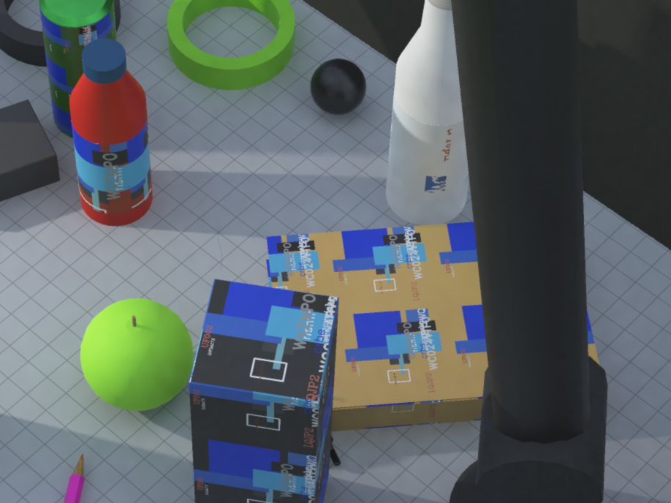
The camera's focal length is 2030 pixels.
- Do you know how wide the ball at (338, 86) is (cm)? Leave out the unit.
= 4
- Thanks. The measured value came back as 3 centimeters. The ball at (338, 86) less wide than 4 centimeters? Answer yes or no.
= yes
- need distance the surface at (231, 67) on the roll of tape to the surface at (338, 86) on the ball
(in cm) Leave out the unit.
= 6
